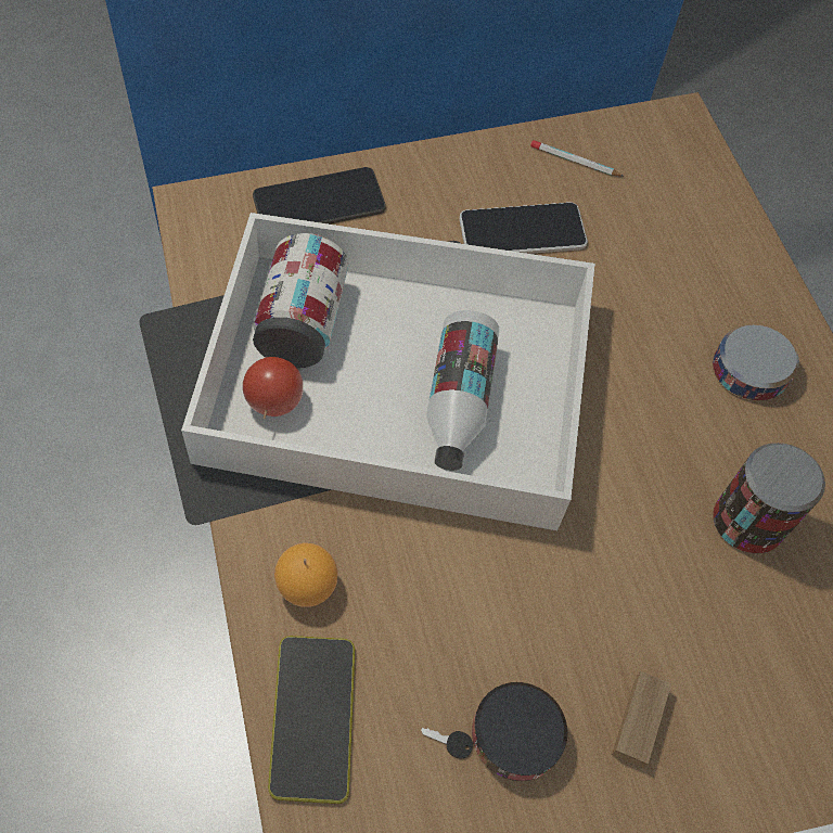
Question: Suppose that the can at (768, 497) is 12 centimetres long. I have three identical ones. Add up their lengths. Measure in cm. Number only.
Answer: 36

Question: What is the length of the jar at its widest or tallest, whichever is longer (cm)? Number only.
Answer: 14.4

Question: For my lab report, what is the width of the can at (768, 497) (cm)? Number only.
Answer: 7.3

